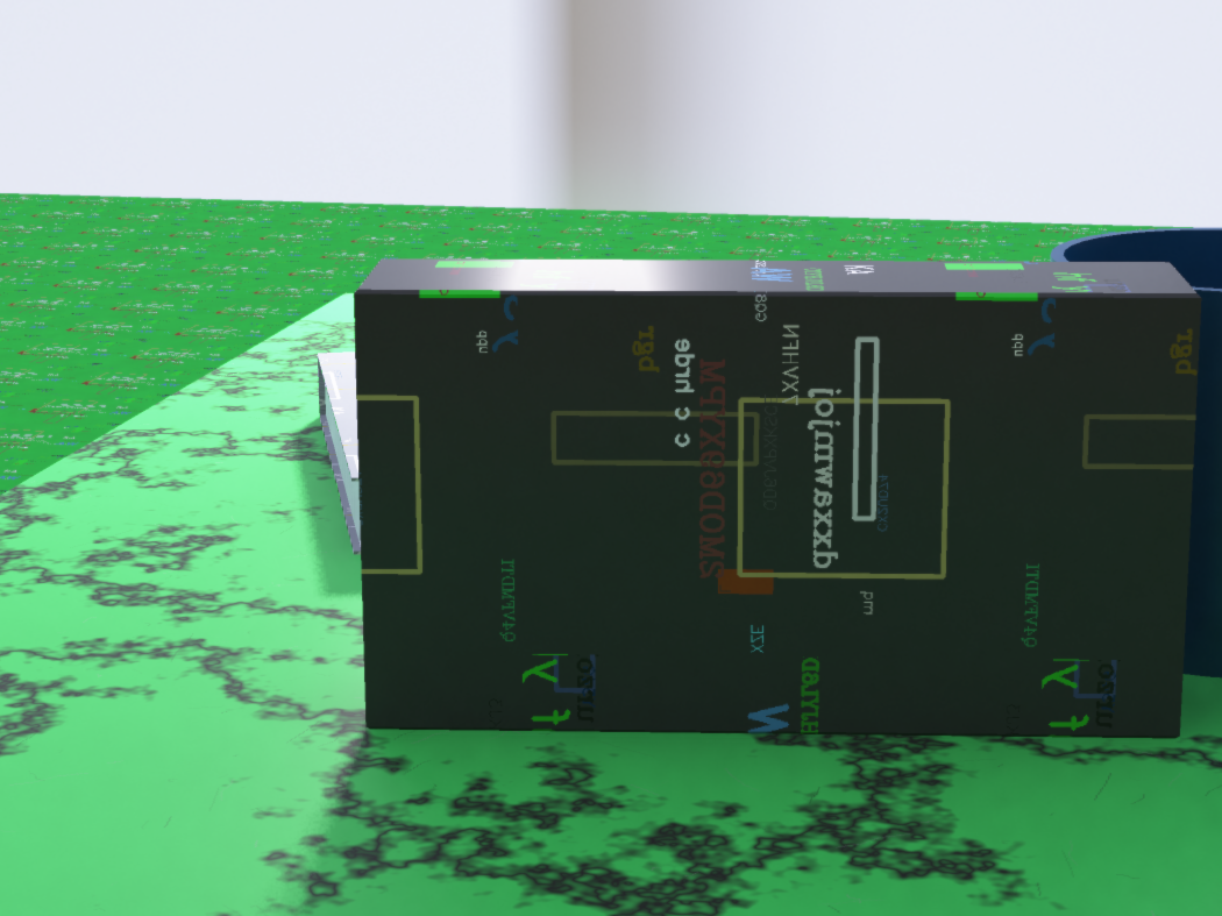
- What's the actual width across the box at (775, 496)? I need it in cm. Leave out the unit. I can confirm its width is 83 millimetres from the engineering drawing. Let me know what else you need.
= 8.3
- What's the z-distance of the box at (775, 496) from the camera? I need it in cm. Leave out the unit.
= 46
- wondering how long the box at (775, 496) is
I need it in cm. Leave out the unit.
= 14.3
